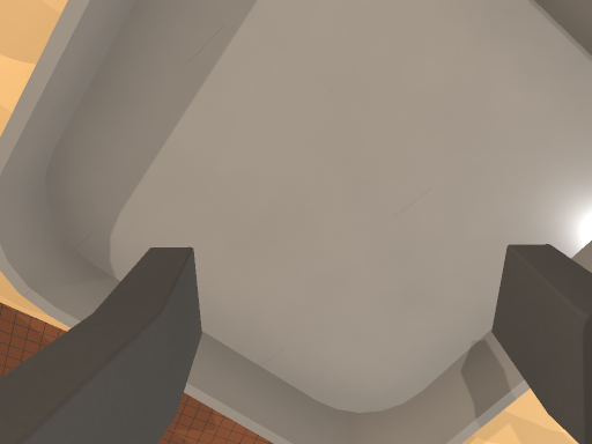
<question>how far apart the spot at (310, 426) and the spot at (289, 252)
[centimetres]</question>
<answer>About 12.1 cm apart.</answer>
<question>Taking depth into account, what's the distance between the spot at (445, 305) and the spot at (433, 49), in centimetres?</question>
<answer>I get 16.1 cm.</answer>
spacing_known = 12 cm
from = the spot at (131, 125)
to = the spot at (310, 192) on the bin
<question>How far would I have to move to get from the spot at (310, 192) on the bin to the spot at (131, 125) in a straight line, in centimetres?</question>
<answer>It's 12 cm, as stated.</answer>
